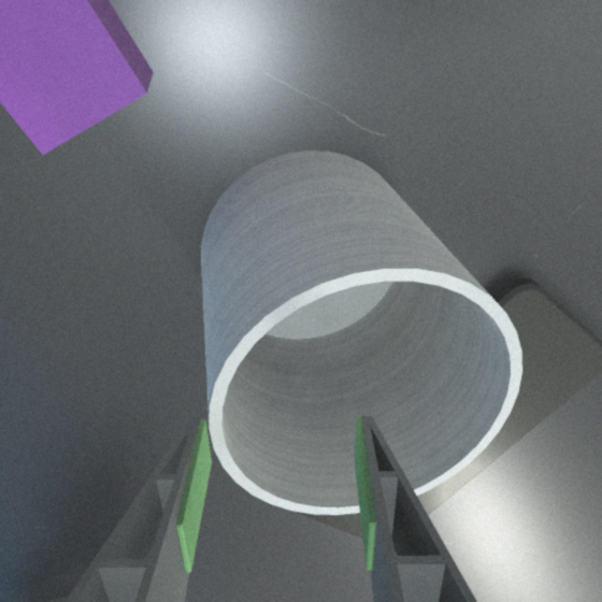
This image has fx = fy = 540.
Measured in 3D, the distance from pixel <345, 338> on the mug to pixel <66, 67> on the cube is 5 inches.
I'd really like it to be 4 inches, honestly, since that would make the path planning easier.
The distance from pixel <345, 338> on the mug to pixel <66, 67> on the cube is 5 inches.
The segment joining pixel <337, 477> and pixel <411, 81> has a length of 5 inches.
